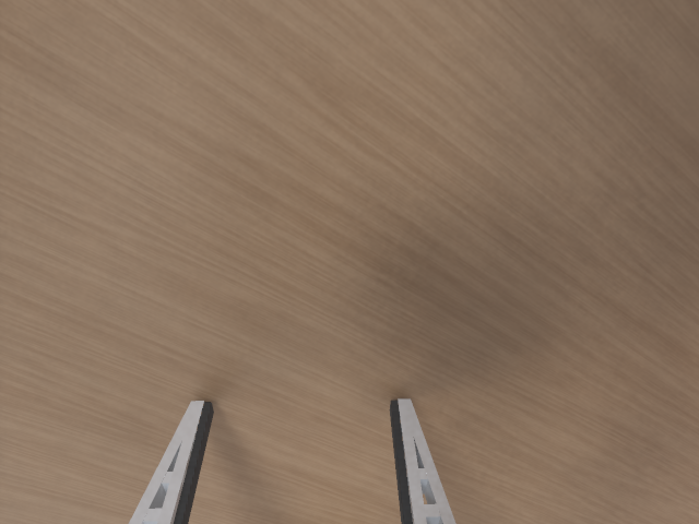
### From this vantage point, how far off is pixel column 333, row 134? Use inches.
Approximately 3.7 inches.

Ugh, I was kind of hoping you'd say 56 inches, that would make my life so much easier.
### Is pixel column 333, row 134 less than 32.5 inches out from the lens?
yep

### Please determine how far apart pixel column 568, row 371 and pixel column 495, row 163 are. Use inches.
Approximately 2.9 inches.

